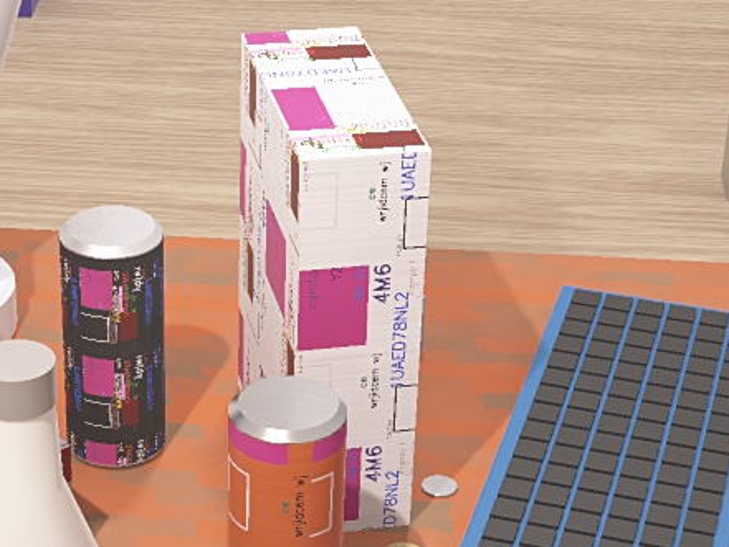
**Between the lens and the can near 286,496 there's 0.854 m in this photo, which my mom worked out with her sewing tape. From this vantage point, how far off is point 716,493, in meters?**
1.005 m.

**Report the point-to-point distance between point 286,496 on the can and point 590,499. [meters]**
0.195 m.

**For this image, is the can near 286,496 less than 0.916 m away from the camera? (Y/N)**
Y.

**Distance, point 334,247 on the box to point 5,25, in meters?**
0.231 m.

